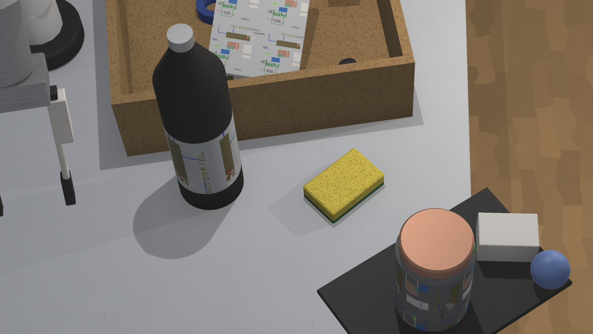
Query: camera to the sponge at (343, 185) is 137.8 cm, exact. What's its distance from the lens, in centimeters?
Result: Relative to the camera, the sponge at (343, 185) sits at a depth of 137.8 cm.
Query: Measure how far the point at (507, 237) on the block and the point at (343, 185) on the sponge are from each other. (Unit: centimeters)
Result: The straight-line distance between the point at (507, 237) on the block and the point at (343, 185) on the sponge is 34.4 cm.
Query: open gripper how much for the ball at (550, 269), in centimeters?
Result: The true width of the ball at (550, 269) is 3.5 cm.
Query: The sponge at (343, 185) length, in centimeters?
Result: Along its longest axis, the sponge at (343, 185) measures 8.7 cm.
